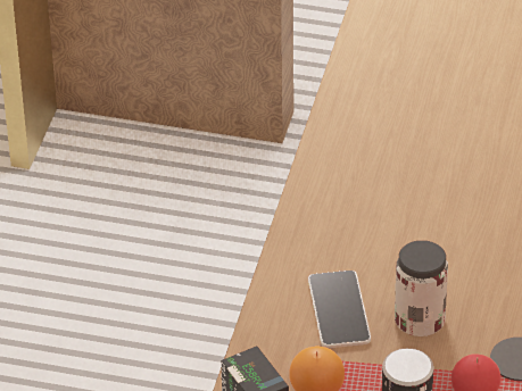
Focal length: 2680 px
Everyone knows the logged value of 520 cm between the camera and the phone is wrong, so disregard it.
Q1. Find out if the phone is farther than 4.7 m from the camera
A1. no

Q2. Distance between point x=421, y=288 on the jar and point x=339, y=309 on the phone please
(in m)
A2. 0.17 m

